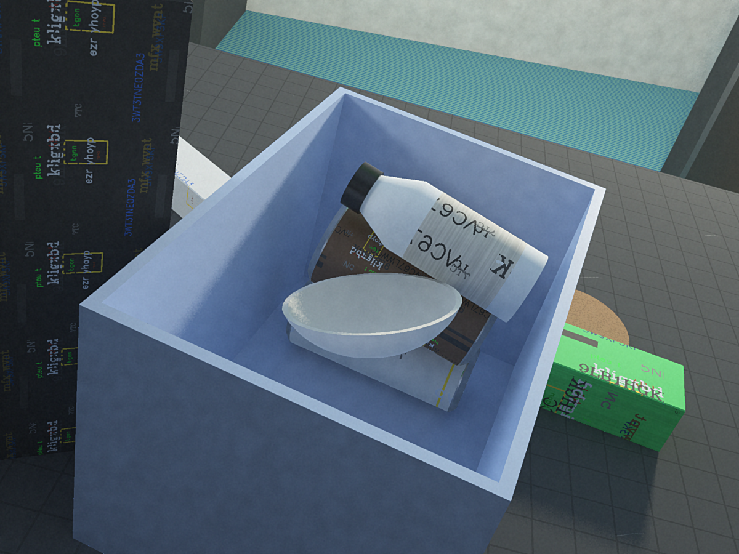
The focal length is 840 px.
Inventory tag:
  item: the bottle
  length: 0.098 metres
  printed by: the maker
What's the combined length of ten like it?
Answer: 0.98 metres
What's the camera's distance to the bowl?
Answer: 0.406 metres
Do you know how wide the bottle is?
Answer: 0.036 metres
